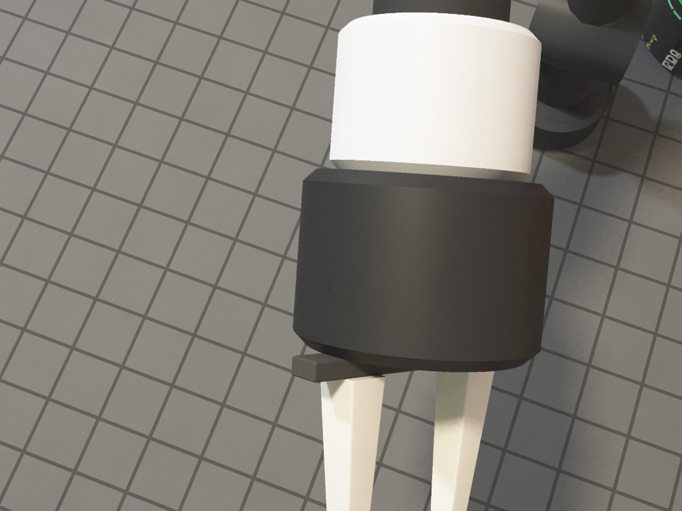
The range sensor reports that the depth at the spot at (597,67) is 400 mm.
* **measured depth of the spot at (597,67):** 400 mm
